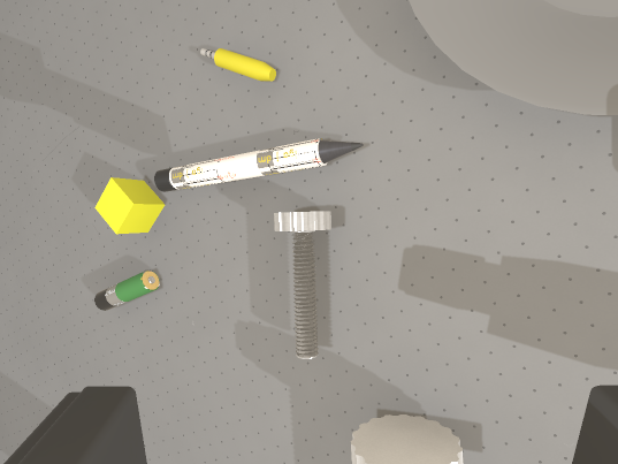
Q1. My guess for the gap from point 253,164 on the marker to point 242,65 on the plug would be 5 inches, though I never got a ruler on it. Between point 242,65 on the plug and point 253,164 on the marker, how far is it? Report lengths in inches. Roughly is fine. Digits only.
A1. 2

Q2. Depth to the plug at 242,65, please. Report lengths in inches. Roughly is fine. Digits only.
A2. 8

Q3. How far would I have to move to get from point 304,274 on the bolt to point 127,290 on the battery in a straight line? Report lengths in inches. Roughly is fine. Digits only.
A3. 5

